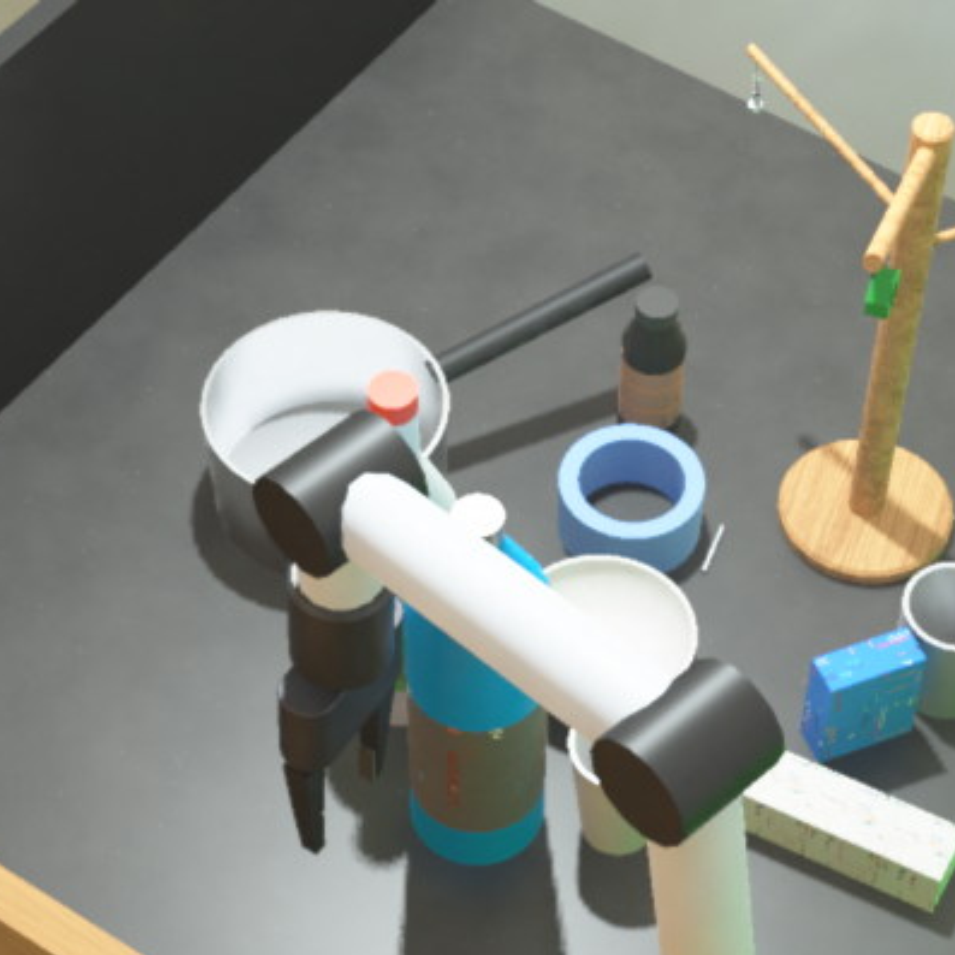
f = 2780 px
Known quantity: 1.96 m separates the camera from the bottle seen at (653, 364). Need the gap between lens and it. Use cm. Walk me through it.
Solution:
Depth ~ 196.0 cm (from the question)
So the depth is 196.0 cm.
